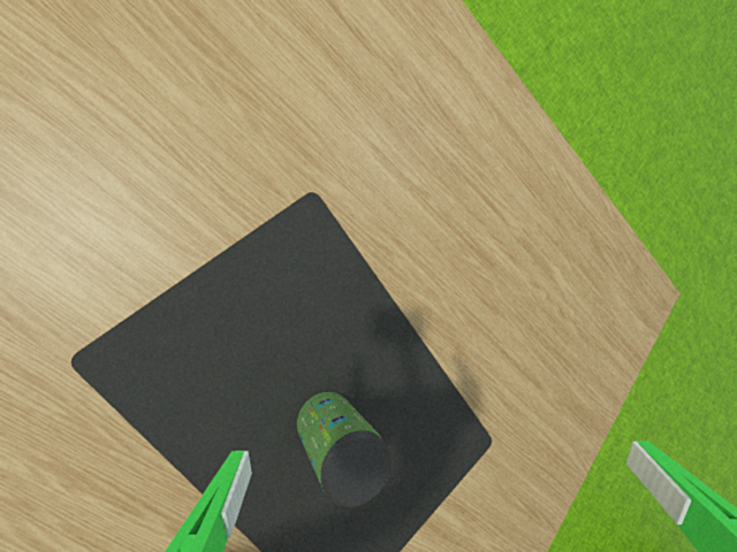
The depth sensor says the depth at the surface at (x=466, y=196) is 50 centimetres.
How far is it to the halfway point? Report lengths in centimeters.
25 centimetres.

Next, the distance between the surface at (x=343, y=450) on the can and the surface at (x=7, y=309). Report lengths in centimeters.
About 32.5 centimetres.

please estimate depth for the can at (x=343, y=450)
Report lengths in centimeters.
About 30.6 centimetres.

